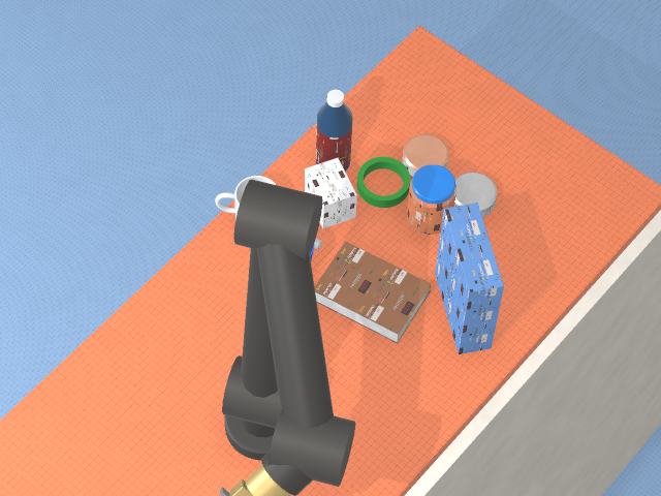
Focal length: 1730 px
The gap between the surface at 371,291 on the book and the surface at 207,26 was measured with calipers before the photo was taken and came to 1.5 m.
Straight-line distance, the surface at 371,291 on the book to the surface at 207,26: 1.5 m.
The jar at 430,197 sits 3.1 m from the camera.
